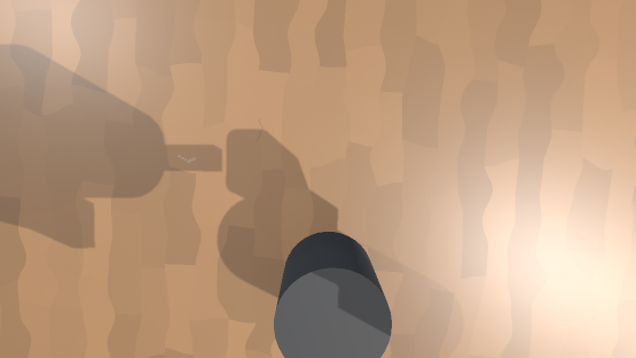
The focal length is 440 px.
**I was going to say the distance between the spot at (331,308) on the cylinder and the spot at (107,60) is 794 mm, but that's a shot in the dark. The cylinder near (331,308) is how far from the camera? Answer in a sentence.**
It's 139 mm away.

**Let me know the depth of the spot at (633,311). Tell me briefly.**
Estimated at 189 mm.

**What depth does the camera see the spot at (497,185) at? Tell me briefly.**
Estimated at 181 mm.

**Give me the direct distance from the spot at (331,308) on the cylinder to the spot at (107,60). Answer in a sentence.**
That's roughly 130 mm.

